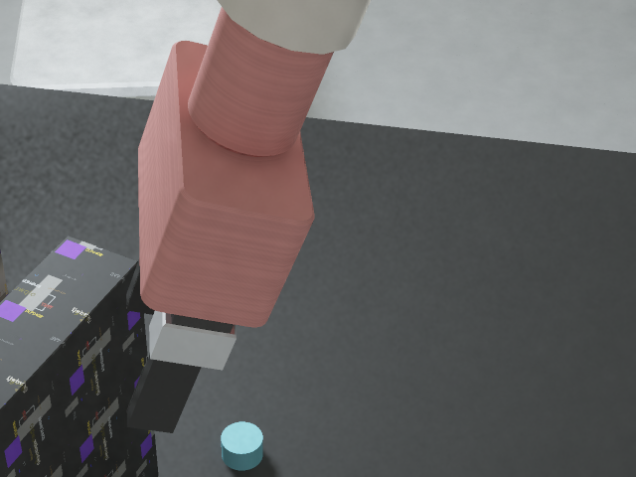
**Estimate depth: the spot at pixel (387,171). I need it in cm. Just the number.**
128.3

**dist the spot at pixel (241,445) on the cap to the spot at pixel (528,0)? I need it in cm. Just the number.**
256.7

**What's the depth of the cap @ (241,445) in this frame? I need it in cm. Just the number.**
98.3

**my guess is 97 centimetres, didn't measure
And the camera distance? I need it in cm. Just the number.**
98.3

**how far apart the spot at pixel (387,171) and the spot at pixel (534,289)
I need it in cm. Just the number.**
21.2

